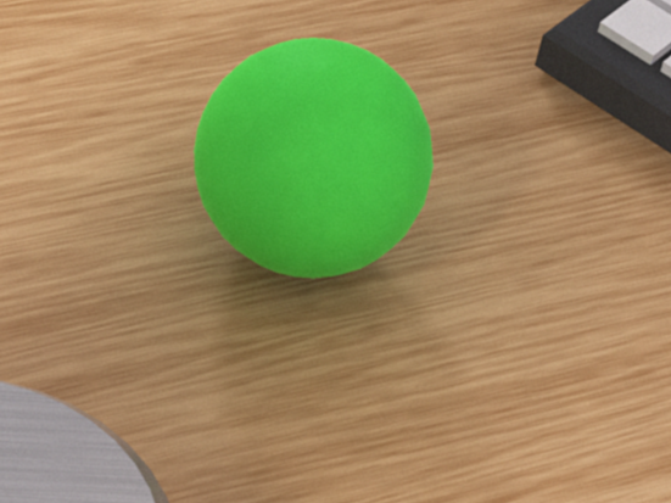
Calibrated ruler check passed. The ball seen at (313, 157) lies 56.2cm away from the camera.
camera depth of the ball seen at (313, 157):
56.2cm.
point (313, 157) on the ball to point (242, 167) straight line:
1.6cm.
